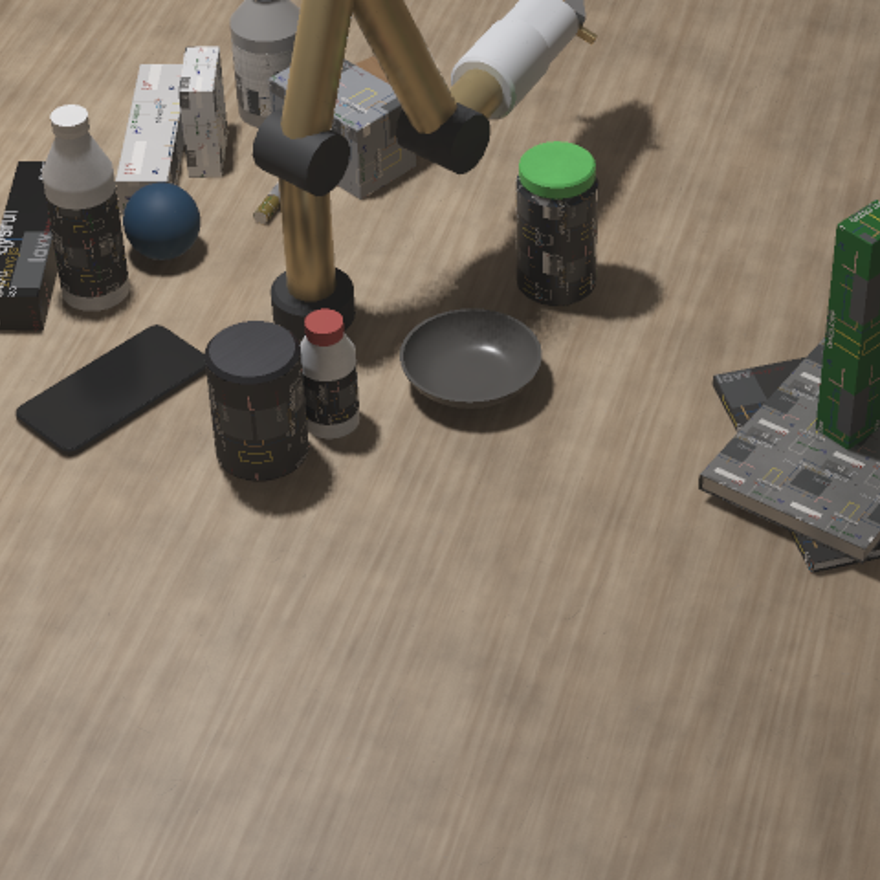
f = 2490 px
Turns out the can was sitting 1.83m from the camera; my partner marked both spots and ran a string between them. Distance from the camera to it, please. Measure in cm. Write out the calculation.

Depth ≈ 183.0 cm (from the question)
Answer: 183.0 cm
